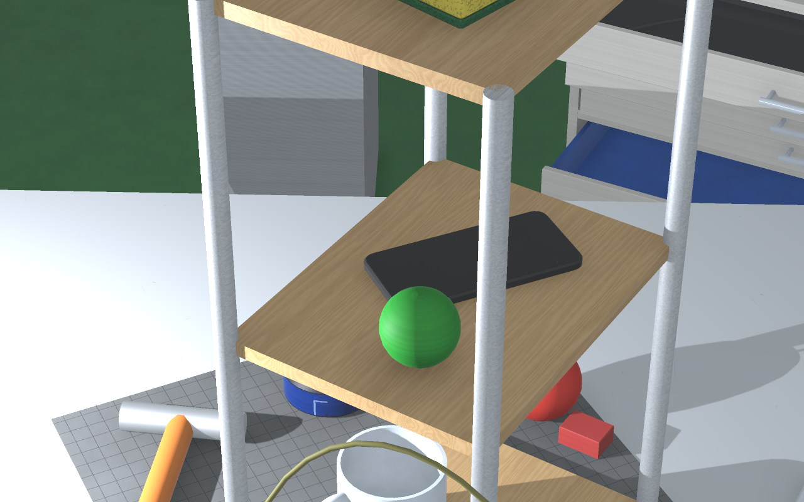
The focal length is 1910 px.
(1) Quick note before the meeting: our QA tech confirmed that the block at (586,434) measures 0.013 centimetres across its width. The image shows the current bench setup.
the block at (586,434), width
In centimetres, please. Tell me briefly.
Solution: Roughly 4 centimetres. The 0.013 centimetres figure must have the wrong number or unit.
